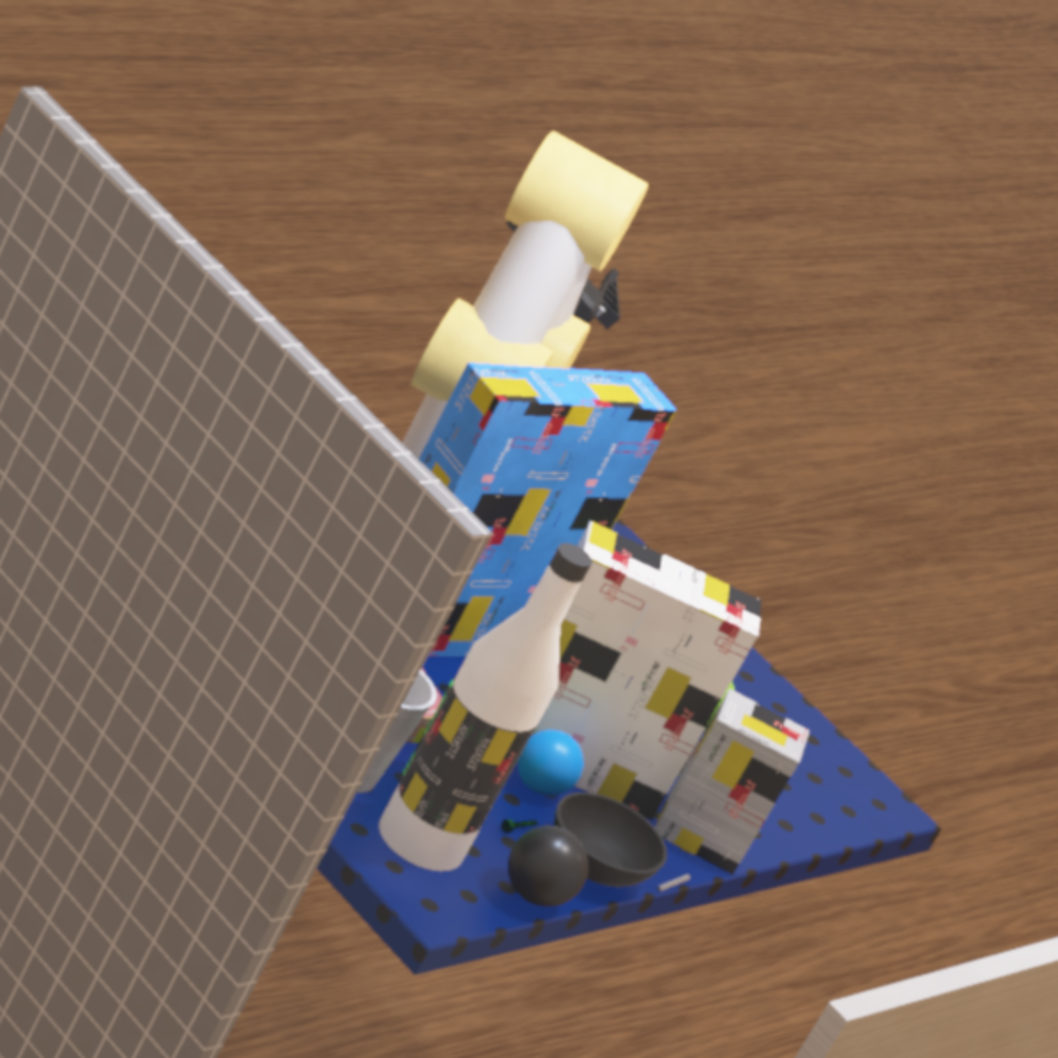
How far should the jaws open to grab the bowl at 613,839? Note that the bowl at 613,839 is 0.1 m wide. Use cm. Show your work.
True span ≈ 10.0 cm, as given
Answer: 10.0 cm
